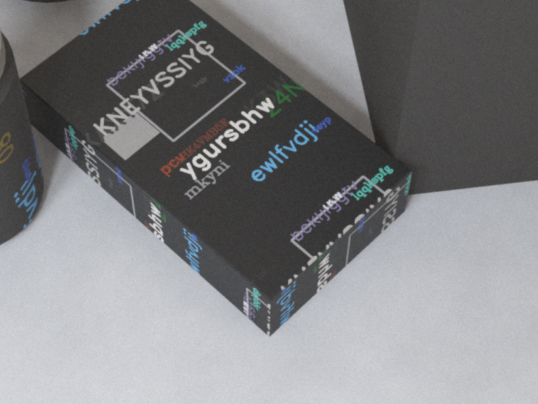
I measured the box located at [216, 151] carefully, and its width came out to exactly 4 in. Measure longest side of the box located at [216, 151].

Approximately 7 in

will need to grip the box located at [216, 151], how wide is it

4 in

